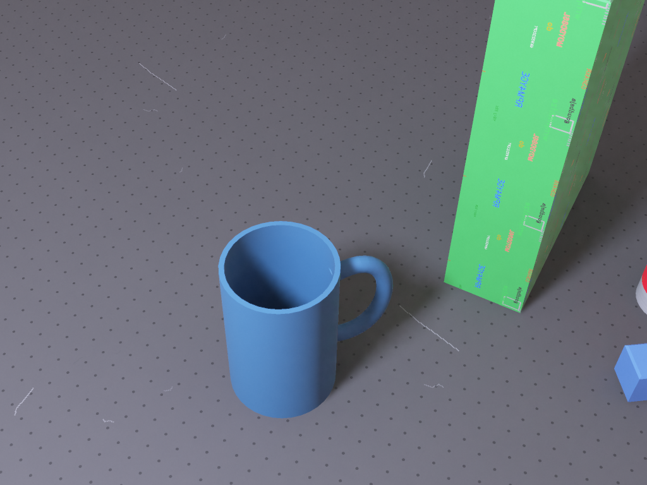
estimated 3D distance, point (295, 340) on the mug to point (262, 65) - 35cm
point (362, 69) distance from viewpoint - 76cm
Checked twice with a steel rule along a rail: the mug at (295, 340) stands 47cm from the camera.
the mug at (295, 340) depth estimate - 47cm
